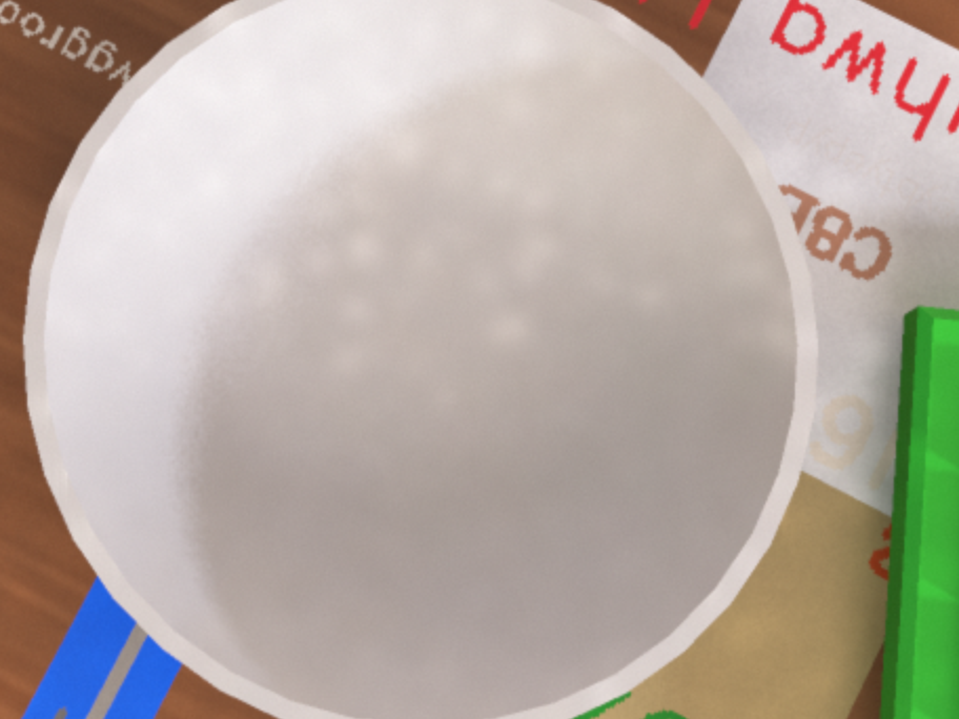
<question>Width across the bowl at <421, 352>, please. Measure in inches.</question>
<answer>about 4.5in</answer>
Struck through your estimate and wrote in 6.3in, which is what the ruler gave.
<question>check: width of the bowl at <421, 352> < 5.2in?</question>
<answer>no</answer>
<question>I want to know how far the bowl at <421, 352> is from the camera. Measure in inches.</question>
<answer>about 26.5in</answer>
